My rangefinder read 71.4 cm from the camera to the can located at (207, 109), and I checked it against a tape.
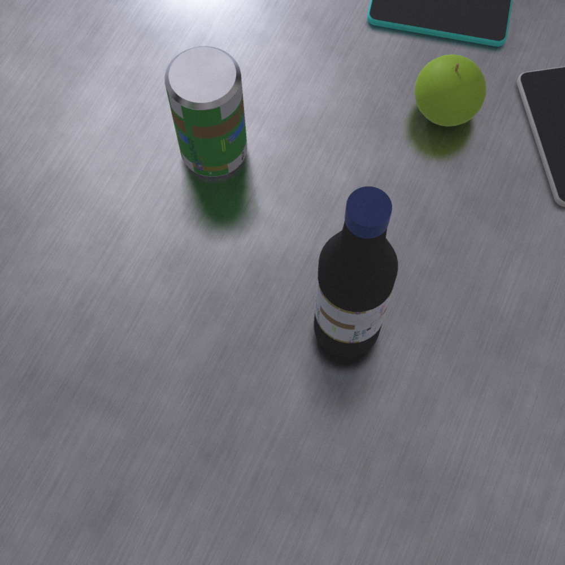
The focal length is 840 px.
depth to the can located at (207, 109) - 71.4 cm
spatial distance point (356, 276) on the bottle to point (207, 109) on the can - 21.4 cm
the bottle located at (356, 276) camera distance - 60.4 cm
